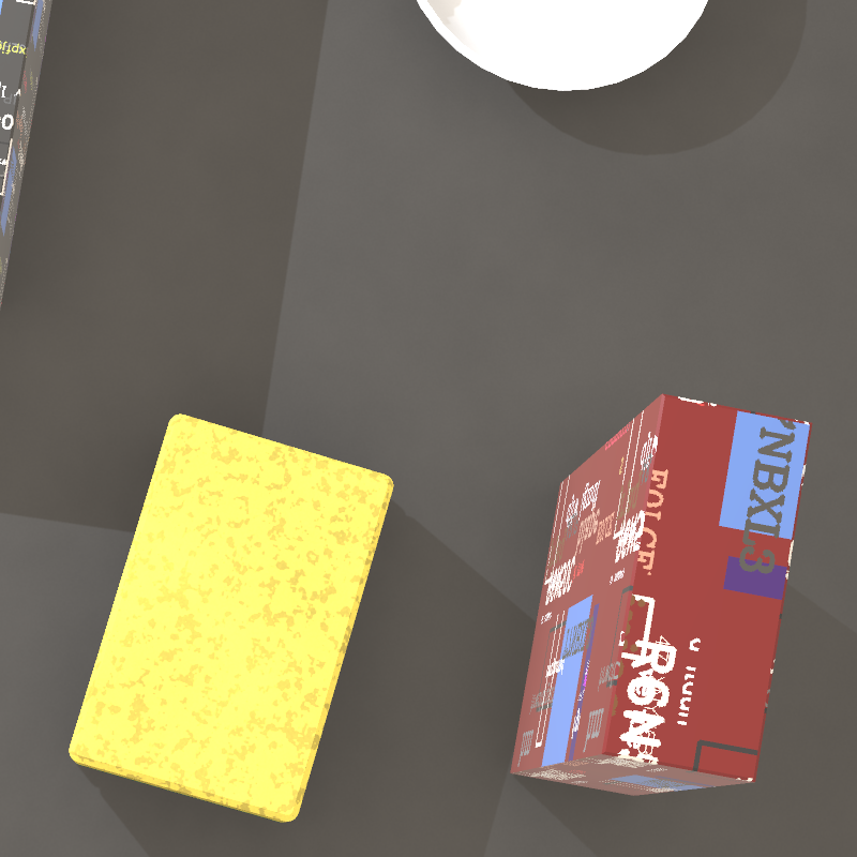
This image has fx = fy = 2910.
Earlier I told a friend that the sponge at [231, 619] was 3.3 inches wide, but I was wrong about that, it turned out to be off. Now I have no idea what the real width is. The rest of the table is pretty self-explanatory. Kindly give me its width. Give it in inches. About 2.8 inches.
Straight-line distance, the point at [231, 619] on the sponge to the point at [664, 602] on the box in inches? About 7.4 inches.
